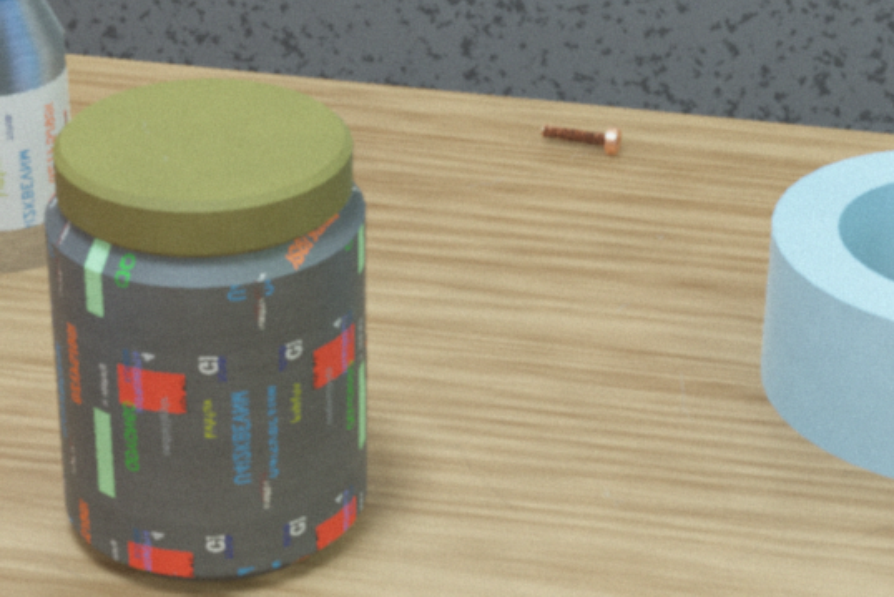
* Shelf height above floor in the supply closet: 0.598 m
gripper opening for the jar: 0.076 m.
